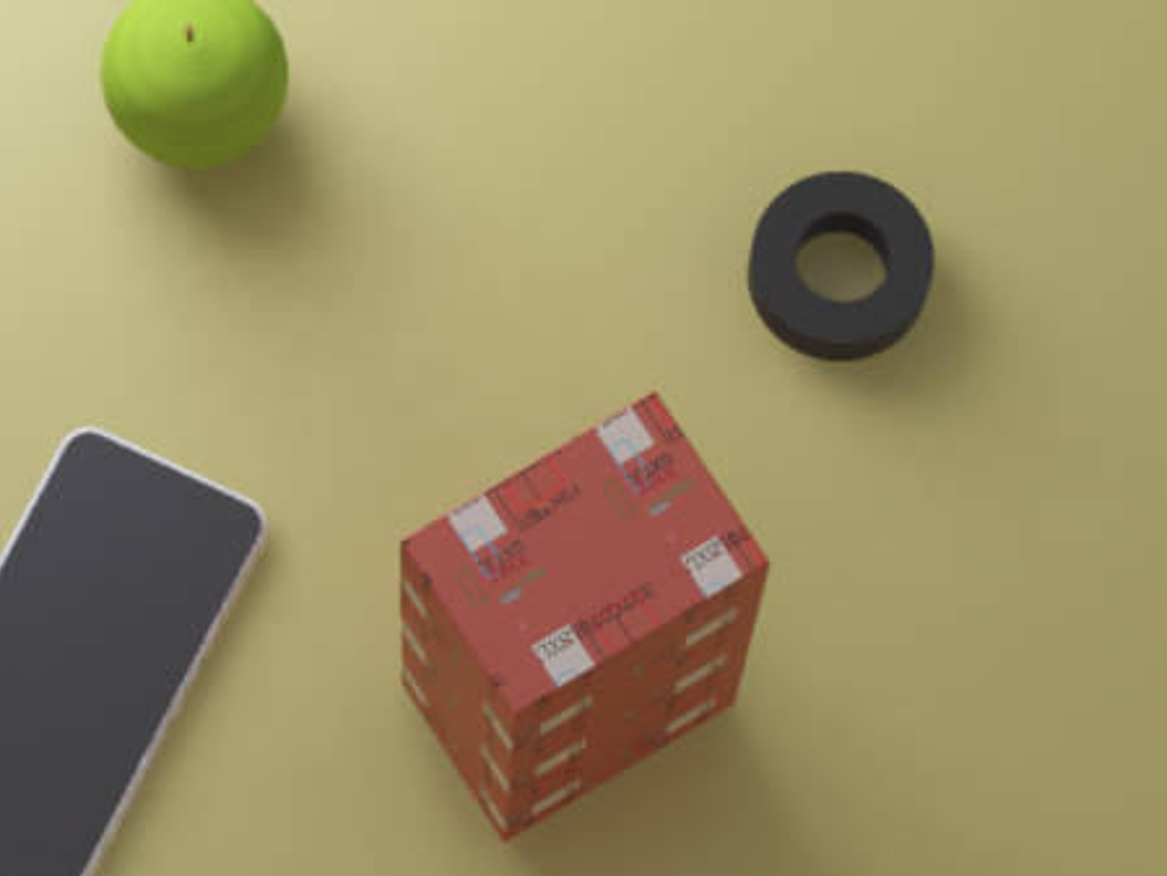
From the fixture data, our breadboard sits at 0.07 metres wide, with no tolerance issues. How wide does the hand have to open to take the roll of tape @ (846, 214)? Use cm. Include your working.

Depth ~ 153.5 cm
Edge pixels: (749, 266), (931, 266)
Span in the image = 931 - 749 = 182 px
Focal length ~ 4560 px
Physical span = depth * span in the image / focal length = 153.5 * 182 / 4560 = 6.1 cm
